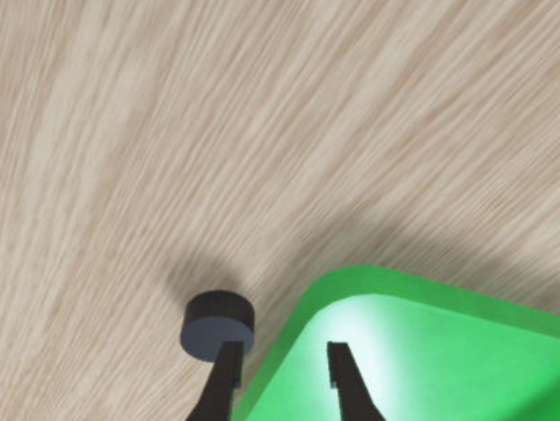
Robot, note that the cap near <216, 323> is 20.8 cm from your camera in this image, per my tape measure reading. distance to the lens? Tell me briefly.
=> It's 20.8 cm, as stated.
